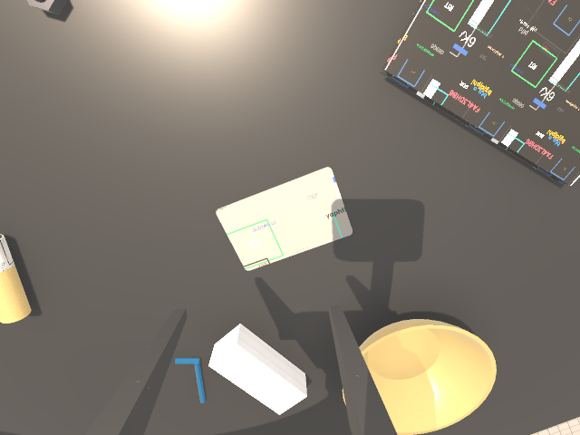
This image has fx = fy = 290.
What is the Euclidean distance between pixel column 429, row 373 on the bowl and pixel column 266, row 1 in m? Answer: Around 0.31 m
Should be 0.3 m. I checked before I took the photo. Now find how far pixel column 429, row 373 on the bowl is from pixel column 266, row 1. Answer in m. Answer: 0.3 m
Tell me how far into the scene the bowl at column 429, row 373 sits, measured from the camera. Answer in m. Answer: Around 0.25 m
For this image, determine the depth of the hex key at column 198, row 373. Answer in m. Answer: Around 0.25 m
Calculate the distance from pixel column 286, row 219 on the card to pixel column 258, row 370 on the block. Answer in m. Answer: Around 0.12 m
